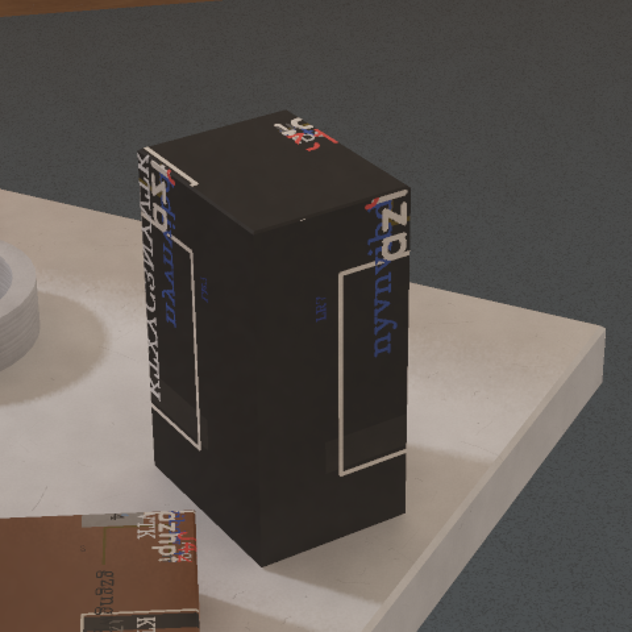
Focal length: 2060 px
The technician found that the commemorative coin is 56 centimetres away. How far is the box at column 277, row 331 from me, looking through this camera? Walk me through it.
Actual span ~ 15.6 cm
Edges: (270, 113), (294, 555)
Span in the image = sqrt((294 - 270)**2 + (555 - 113)**2) = 443 px
Depth = focal length * actual span / span in the image = 2060 * 15.6 / 443 = 72.5 cm
